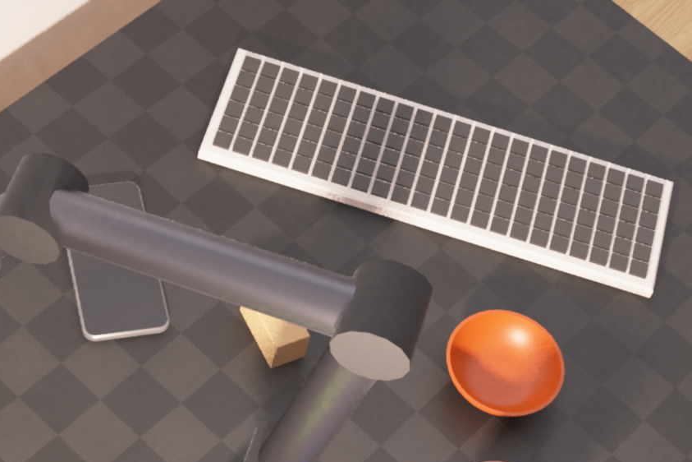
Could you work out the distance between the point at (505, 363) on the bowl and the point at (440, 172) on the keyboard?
0.2 meters

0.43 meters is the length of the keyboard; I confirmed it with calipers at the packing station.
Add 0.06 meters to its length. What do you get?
0.49 meters

